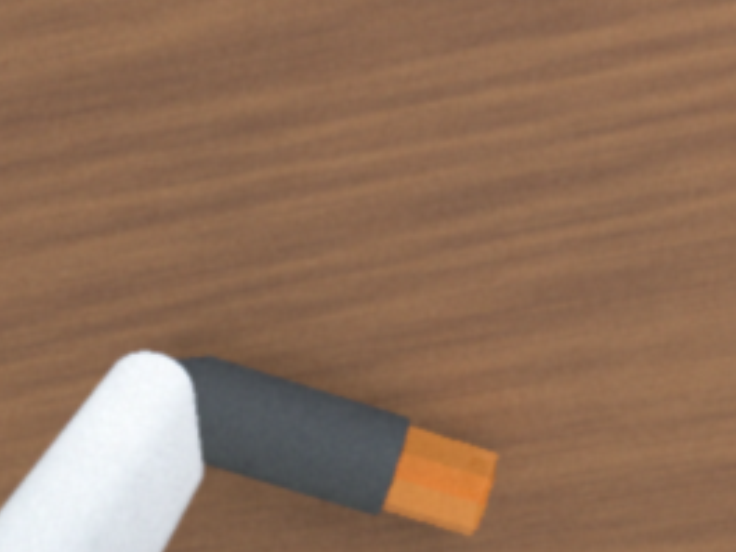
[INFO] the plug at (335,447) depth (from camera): 166 millimeters
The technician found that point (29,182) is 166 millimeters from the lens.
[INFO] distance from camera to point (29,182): 166 millimeters
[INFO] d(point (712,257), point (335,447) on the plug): 62 millimeters
